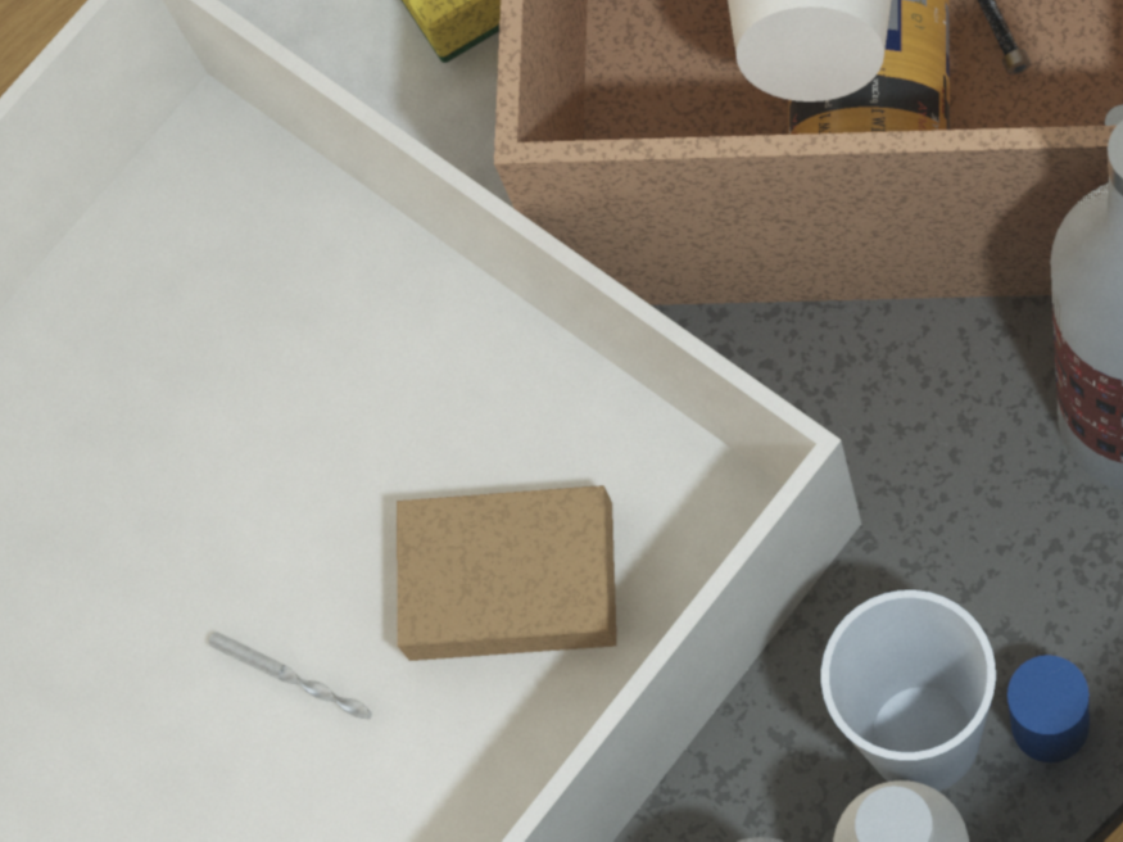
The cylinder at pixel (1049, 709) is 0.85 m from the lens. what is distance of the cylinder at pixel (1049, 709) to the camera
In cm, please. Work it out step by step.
Depth = 85.0 cm, as given
No estimate is needed, so the answer is 85.0 cm.
